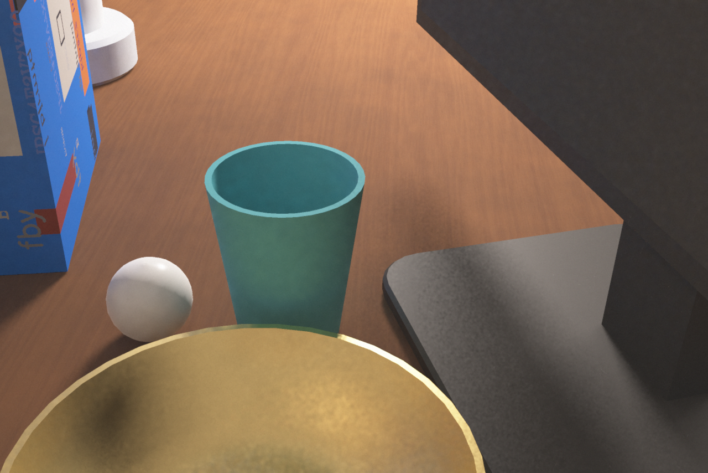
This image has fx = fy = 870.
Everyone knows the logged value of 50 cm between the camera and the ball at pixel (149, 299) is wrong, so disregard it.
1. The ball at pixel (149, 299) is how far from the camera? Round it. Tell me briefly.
About 39 cm from the camera.
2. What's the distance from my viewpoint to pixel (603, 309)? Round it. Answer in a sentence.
It's 43 cm away.
